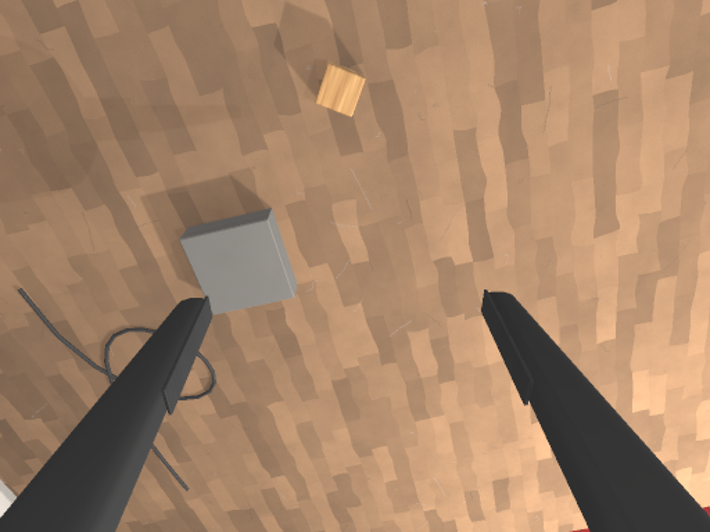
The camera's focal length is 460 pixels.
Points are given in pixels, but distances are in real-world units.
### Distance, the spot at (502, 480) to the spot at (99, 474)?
The straight-line distance between the spot at (502, 480) and the spot at (99, 474) is 544mm.

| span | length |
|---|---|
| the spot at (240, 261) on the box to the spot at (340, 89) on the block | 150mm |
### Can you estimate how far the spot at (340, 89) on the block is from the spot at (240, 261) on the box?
Between the spot at (240, 261) on the box and the spot at (340, 89) on the block, the distance is 150mm.

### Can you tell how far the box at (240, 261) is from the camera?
In camera coordinates, the box at (240, 261) has a depth of 362mm.

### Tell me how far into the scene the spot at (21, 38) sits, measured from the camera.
The spot at (21, 38) has a depth from the camera of 309mm.

